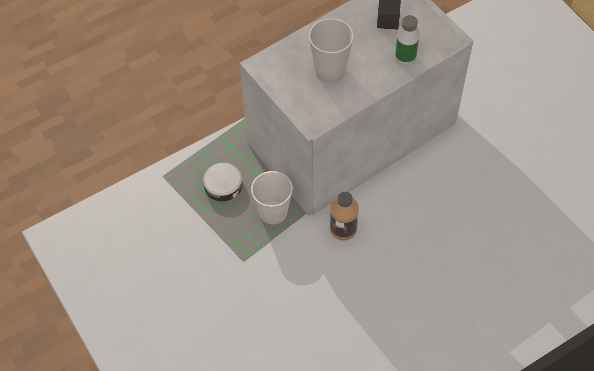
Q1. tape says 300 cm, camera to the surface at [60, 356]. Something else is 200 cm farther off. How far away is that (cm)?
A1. 500 cm.

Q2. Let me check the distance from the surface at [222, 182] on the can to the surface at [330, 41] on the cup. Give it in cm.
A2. 41 cm.

